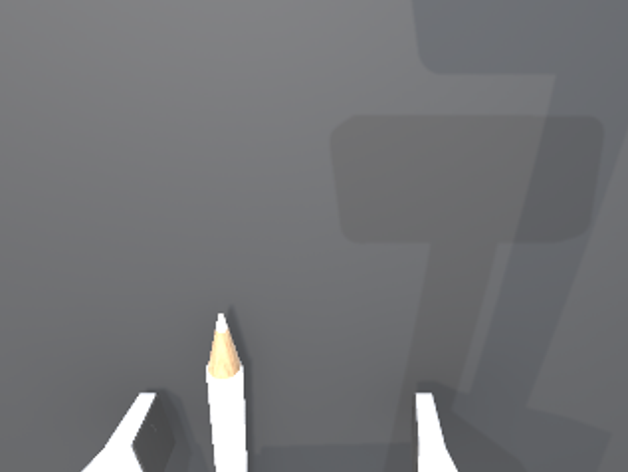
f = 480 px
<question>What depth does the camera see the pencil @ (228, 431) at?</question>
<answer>5.7 in</answer>
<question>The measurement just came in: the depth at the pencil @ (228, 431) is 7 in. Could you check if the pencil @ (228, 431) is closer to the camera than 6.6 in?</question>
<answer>Nope</answer>
